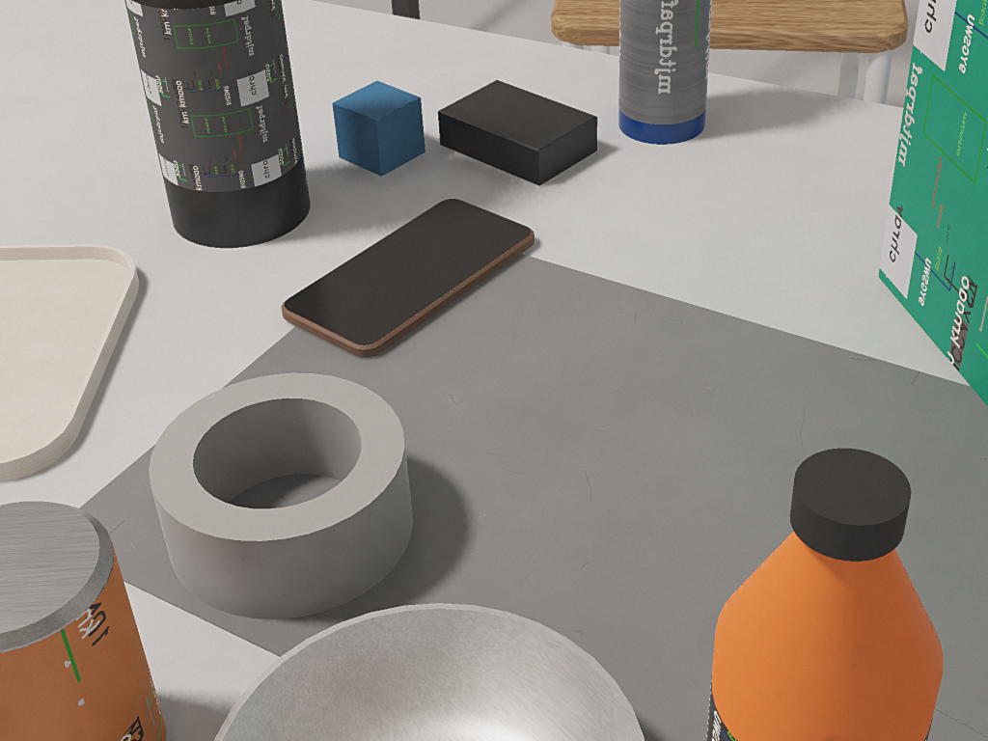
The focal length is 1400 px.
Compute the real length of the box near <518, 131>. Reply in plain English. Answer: 3.9 in or so.
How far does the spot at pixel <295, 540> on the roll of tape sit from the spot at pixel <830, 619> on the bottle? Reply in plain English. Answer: I'd say 10.8 in.
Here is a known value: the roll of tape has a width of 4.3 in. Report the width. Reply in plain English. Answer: I'll go with the given 4.3 in.
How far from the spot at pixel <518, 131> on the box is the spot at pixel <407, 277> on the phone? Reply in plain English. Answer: I get 6.1 in.
